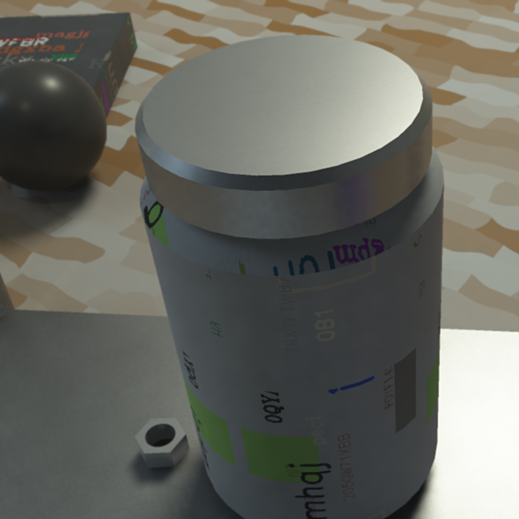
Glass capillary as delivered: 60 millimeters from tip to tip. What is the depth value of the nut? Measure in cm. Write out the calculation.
Actual size ≈ 1.3 cm
Edge pixels: (139, 450), (185, 435)
Size in pixels = sqrt((185 - 139)^2 + (450 - 435)^2) = 48 px
Focal length ≈ 900 px
Depth = focal length * actual size / size in pixels = 900 * 1.3 / 48 = 24.4 cm
